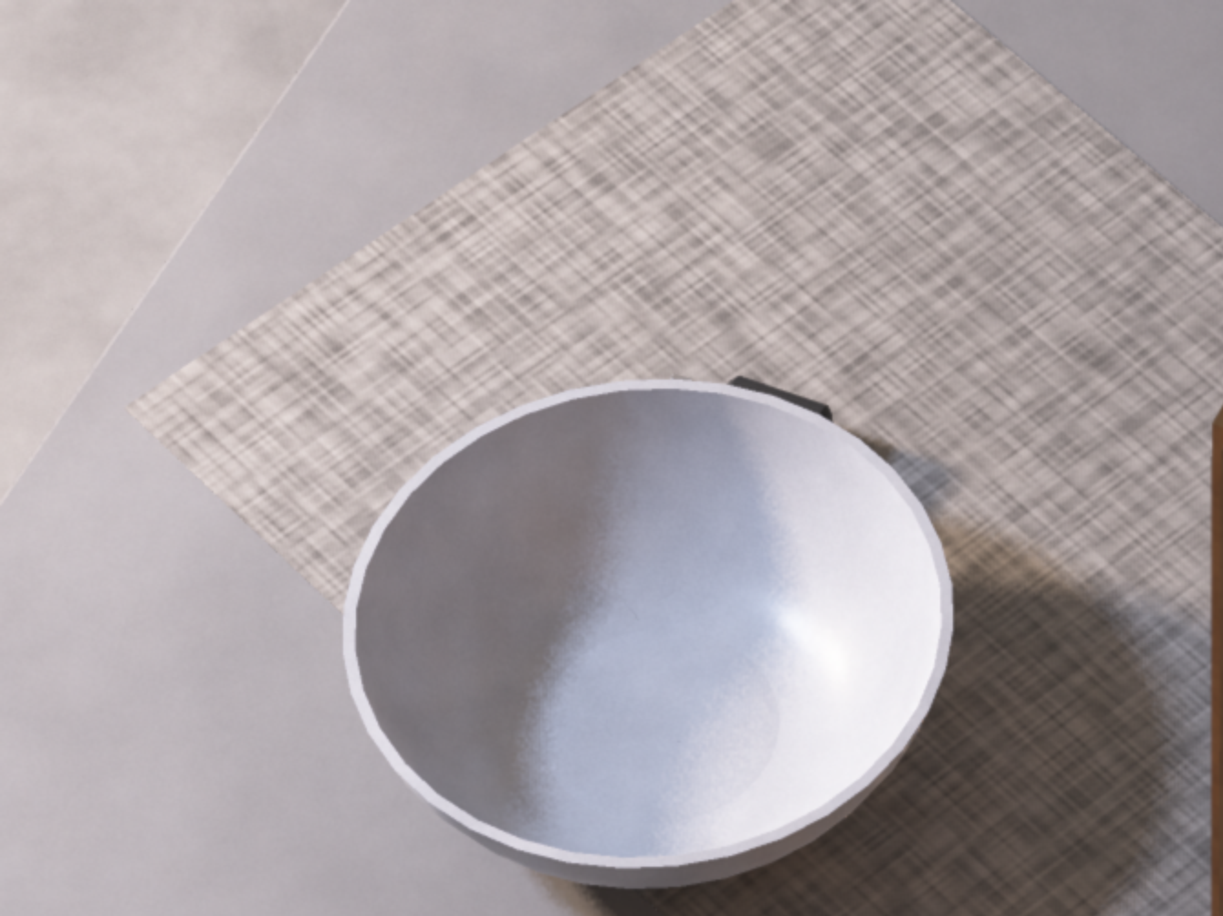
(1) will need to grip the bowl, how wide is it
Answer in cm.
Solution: 15 centimeters
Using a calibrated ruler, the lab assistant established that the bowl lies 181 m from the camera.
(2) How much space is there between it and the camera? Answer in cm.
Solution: About 181 centimeters, going by the photo. Is 181 m a typo?
